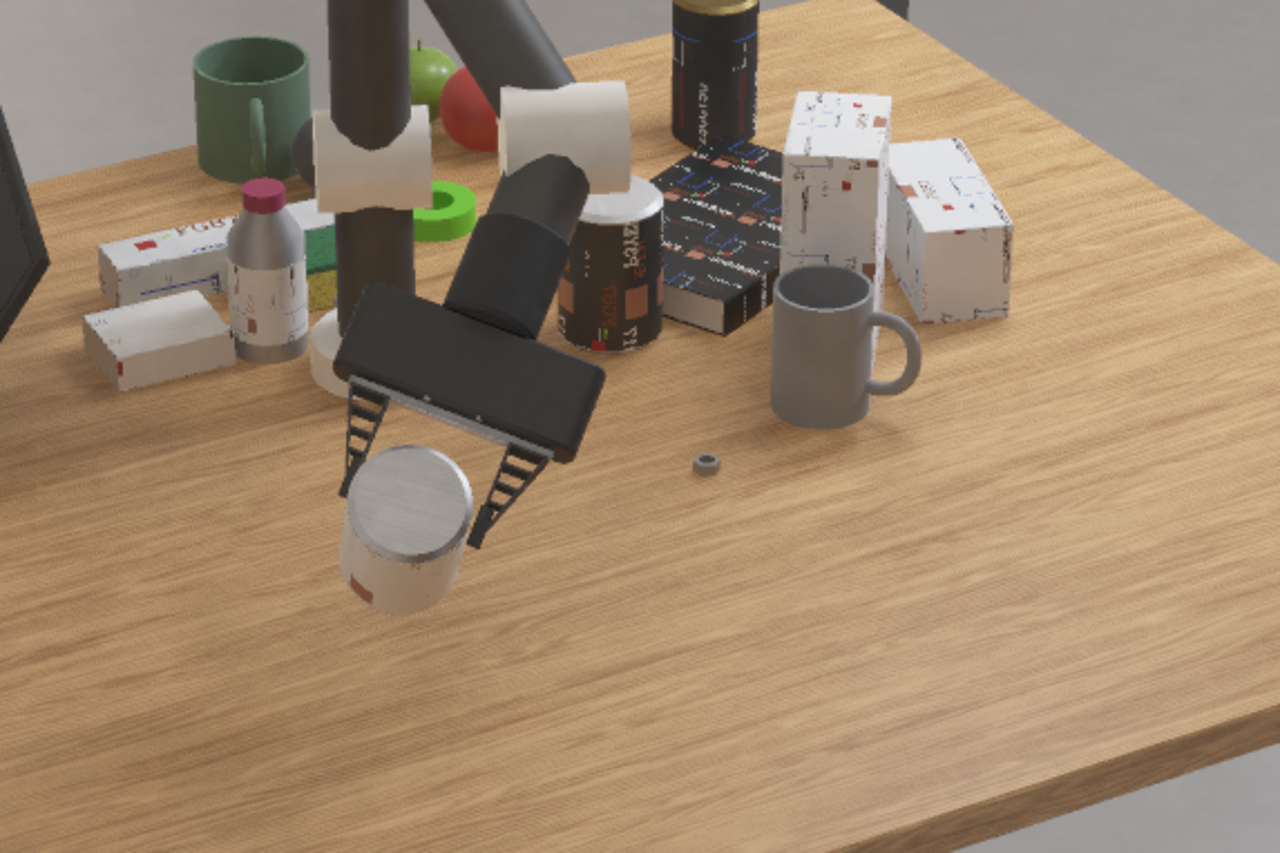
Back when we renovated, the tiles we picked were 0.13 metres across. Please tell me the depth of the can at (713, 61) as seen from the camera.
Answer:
3.01 metres.
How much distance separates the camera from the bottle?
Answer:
2.74 metres.
